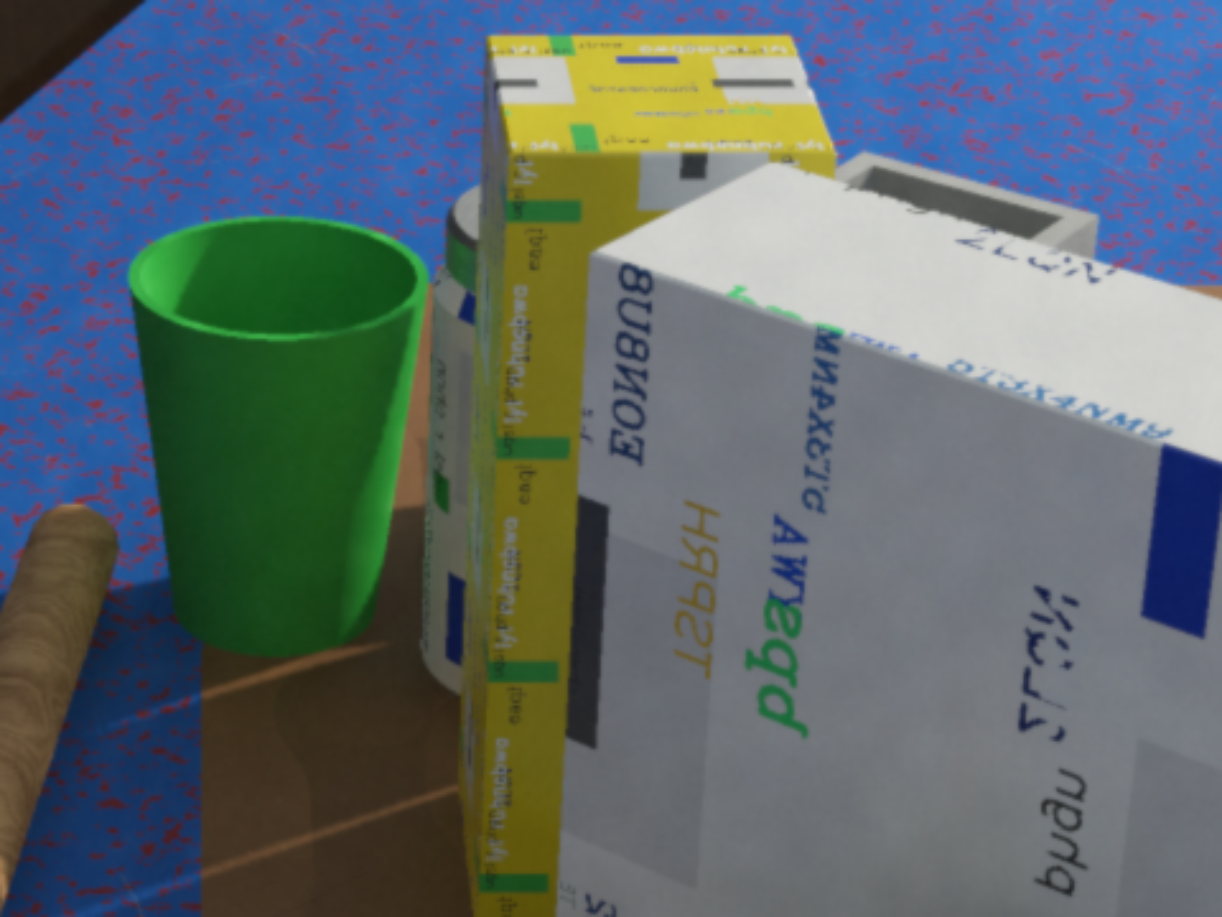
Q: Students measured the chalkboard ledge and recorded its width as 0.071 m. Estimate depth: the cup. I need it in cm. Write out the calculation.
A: True size ≈ 6.6 cm
Edge pixels: (154, 452), (407, 418)
Size in the image = √((407 − 154)² + (452 − 418)²) = 255 px
Focal length ≈ 4000 px
Distance = focal length × true size / size in the image = 4000 × 6.6 / 255 = 103.5 cm
